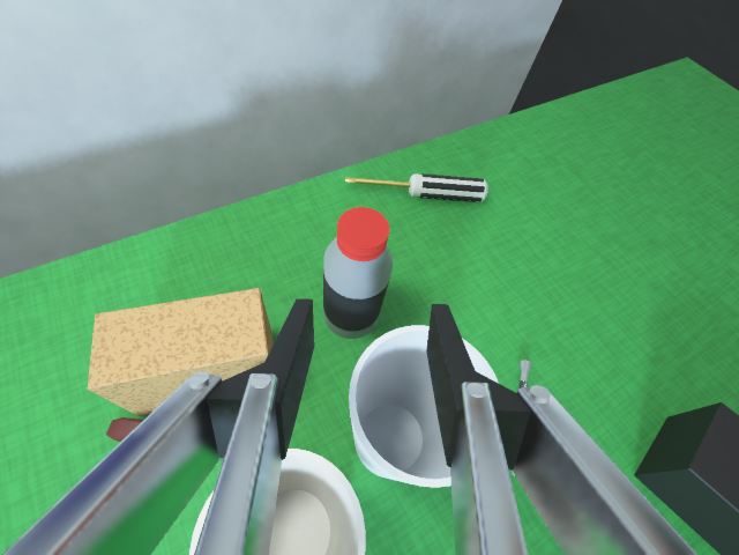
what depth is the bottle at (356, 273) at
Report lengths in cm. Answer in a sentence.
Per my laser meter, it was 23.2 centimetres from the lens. That's 23.2 centimetres.
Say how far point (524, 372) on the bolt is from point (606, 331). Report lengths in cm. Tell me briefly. 9.6 centimetres
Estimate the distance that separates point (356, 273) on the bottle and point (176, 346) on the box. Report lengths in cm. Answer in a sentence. I get 11 centimetres.
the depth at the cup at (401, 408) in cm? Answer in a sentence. The depth is 27.8 centimetres.
